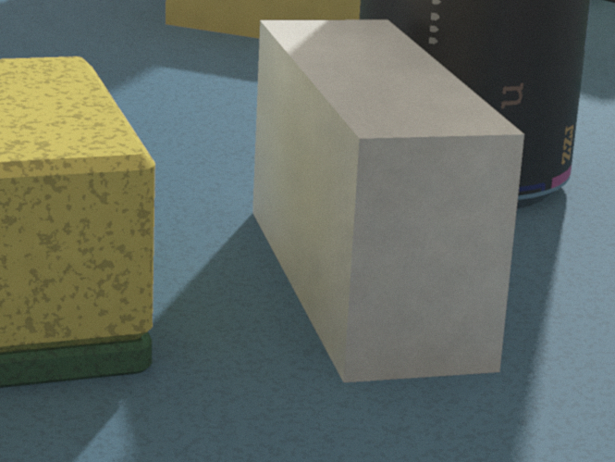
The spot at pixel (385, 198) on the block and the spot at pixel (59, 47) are 9.2 inches apart.
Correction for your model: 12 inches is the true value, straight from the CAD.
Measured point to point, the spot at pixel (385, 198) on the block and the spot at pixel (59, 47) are 12 inches apart.
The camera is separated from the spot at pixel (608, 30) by 25.8 inches.
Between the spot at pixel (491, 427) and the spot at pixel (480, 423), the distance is 0.1 inches.
